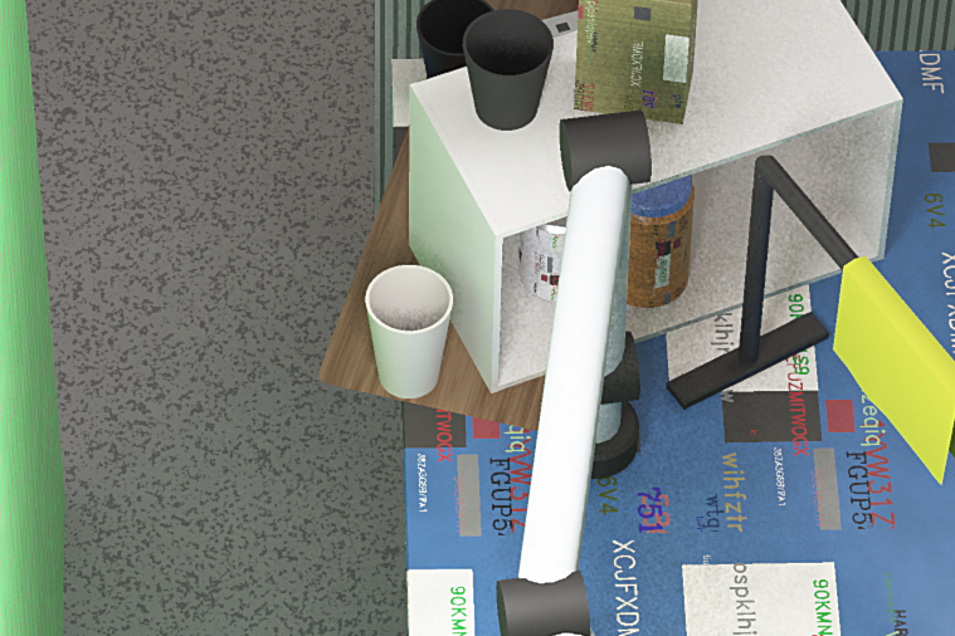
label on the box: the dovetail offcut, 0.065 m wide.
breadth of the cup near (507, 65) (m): 0.07
